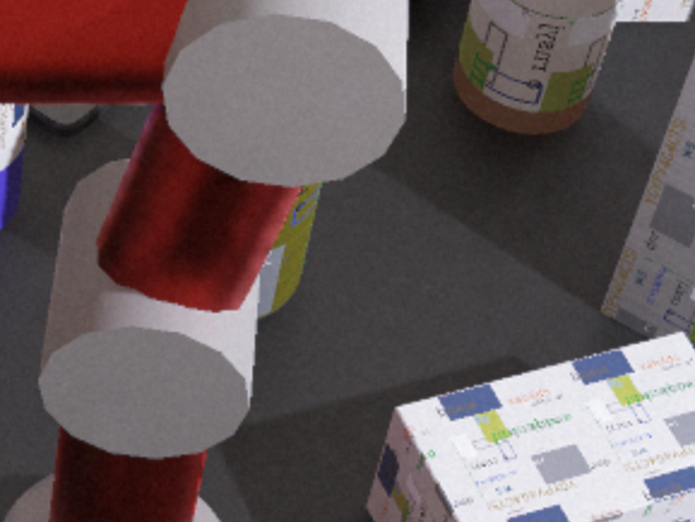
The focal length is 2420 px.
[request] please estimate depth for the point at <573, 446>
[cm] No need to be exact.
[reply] about 94 centimetres
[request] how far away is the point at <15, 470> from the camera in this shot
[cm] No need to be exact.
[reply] about 97 centimetres
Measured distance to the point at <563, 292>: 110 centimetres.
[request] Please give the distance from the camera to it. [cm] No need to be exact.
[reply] 110 centimetres
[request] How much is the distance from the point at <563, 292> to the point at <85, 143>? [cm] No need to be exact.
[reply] about 23 centimetres
